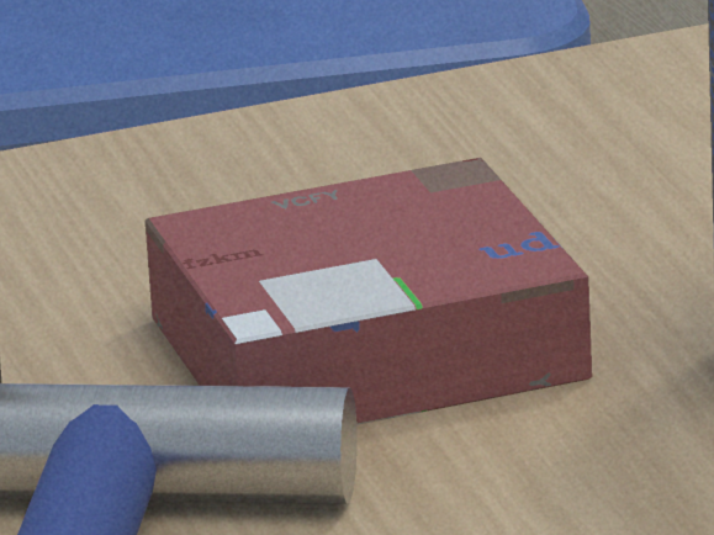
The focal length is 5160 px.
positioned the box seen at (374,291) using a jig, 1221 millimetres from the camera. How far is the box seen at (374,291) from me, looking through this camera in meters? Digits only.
1.221

